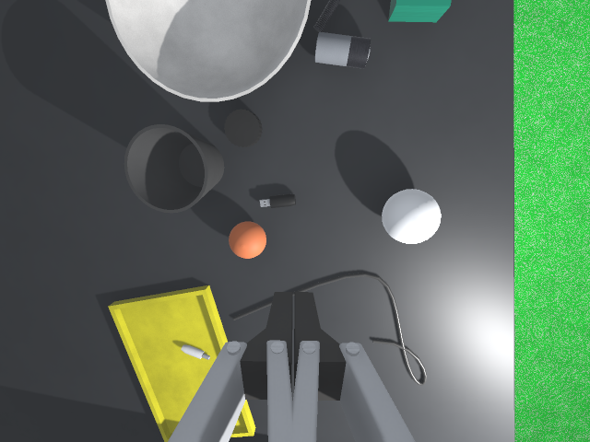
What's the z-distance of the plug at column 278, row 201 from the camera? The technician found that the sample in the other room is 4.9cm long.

~33.1cm

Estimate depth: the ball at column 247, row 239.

~31.6cm

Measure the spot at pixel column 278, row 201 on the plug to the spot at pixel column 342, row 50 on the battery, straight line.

~16.2cm

